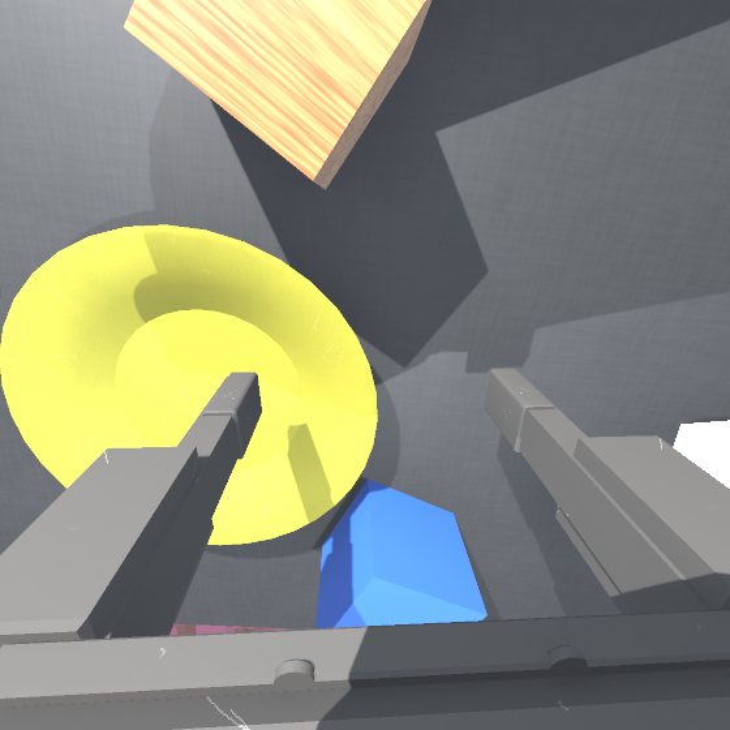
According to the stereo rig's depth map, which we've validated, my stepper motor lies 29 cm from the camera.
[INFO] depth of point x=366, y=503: 17 cm
